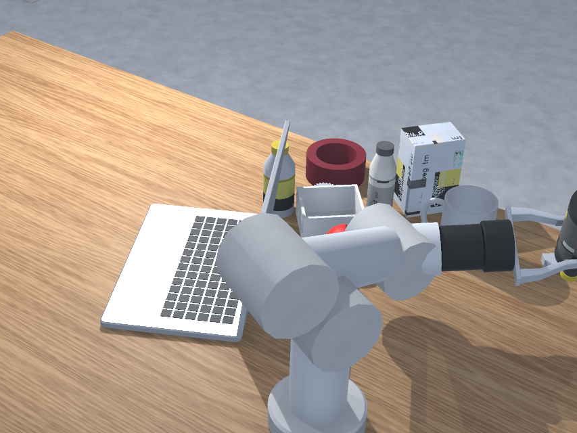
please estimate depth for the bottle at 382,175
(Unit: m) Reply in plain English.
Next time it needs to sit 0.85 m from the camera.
The bottle at 382,175 is at a depth of 1.61 m.
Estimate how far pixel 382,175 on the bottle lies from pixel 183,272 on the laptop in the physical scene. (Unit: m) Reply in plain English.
Measured in 3D, the distance from pixel 183,272 on the laptop to pixel 382,175 on the bottle is 0.38 m.
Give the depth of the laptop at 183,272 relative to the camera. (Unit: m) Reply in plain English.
The camera is separated from the laptop at 183,272 by 1.51 m.
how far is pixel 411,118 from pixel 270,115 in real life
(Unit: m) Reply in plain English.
Measured point to point, pixel 270,115 and pixel 411,118 are 0.5 m apart.
